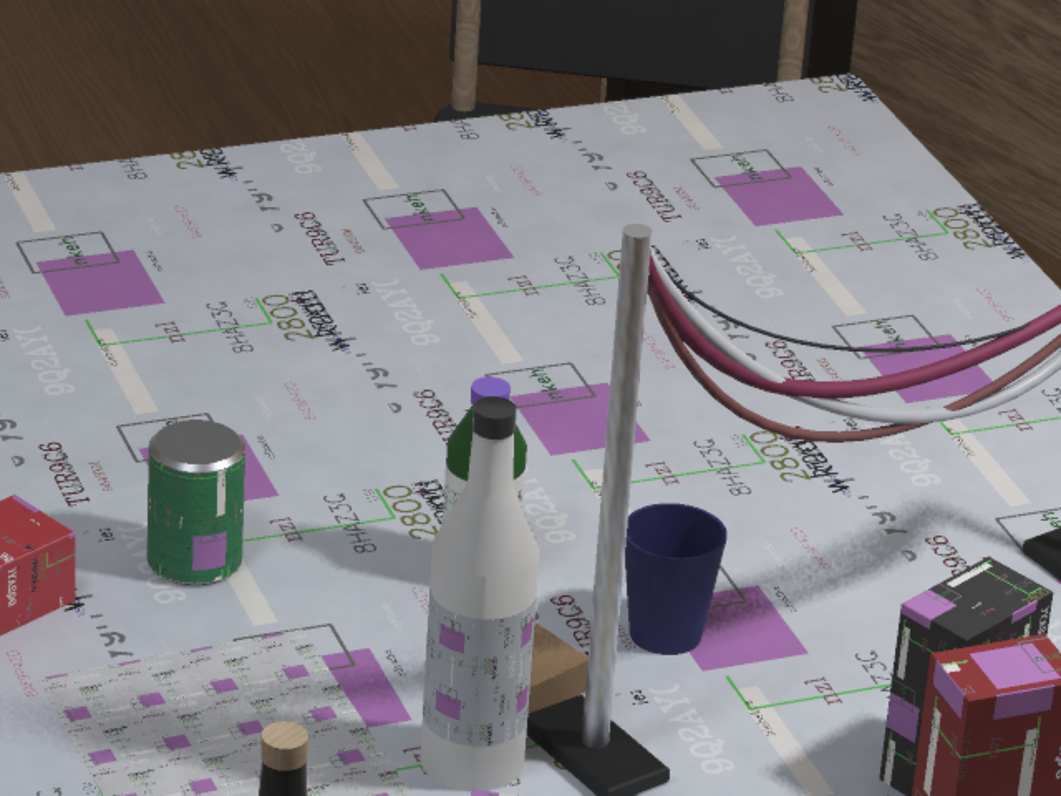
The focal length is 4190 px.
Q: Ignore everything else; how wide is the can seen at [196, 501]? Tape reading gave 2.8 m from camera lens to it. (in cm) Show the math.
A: Depth = 280.0 cm (as stated)
Endpoints: (148, 502), (242, 502)
Span in pixels = 242 − 148 = 94 px
Real span = depth × span in pixels ÷ focal length = 280.0 × 94 ÷ 4190 = 6.3 cm
